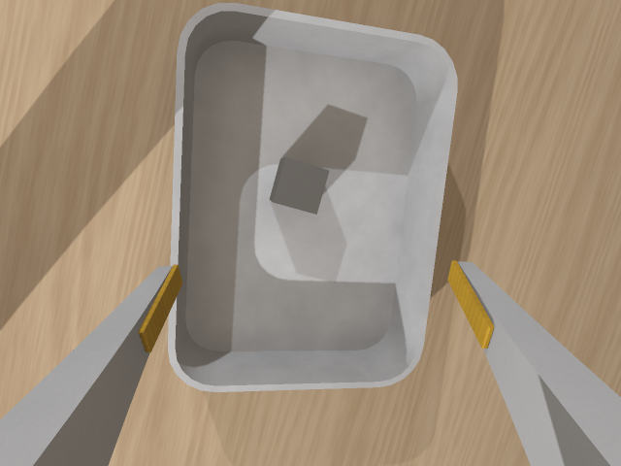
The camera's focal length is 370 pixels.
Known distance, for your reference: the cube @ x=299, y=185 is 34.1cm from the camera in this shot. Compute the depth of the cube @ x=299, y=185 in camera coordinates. 34.1cm
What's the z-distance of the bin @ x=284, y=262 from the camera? 39.3cm
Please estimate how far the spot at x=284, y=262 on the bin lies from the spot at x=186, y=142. 15.3cm
